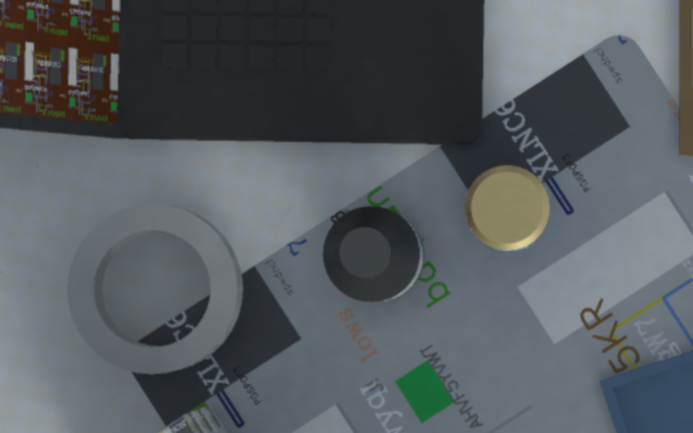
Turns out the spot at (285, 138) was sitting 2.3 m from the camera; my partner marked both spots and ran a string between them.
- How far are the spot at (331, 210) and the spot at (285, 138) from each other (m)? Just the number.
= 0.06
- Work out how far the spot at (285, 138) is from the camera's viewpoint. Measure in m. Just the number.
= 2.3
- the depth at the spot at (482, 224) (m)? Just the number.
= 2.17
